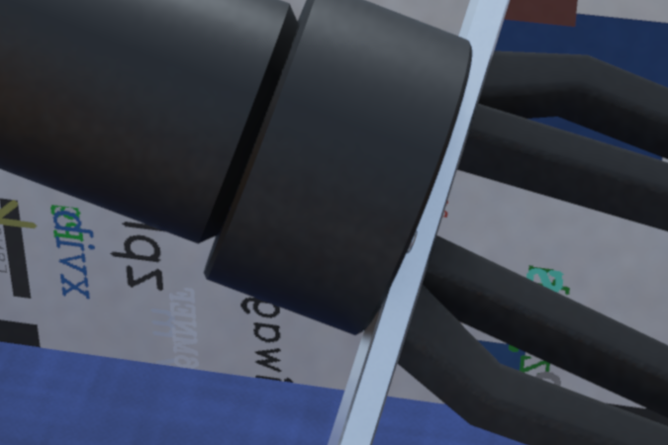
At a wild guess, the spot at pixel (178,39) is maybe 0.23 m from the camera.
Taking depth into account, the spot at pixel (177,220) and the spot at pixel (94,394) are 0.206 m apart.
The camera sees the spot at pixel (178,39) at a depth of 0.35 m.
